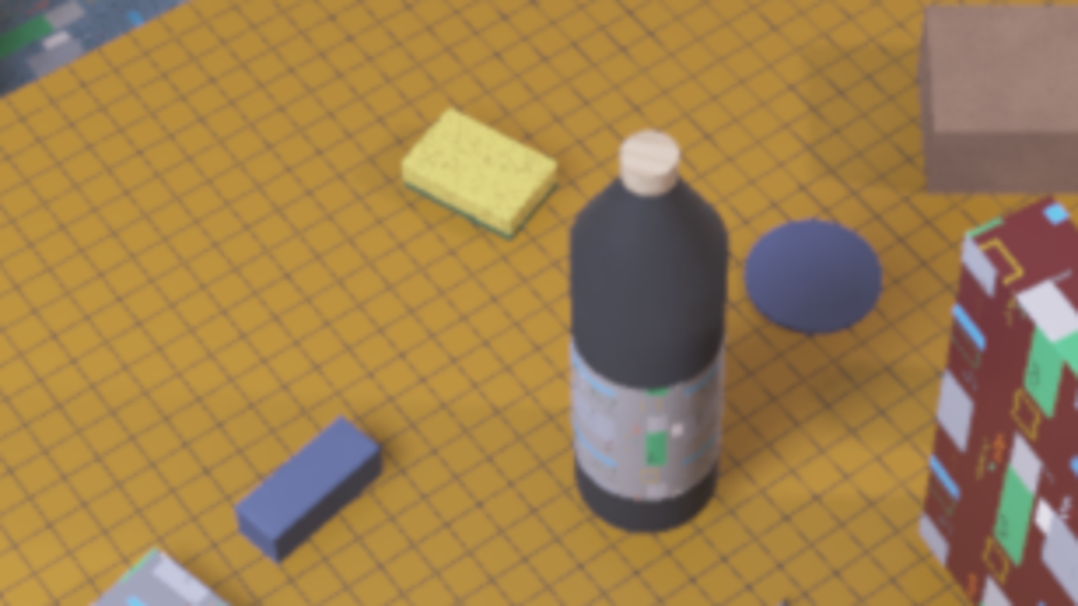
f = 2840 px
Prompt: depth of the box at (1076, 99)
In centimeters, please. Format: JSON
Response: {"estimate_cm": 182}

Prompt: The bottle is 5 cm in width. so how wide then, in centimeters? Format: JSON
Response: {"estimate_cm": 5}

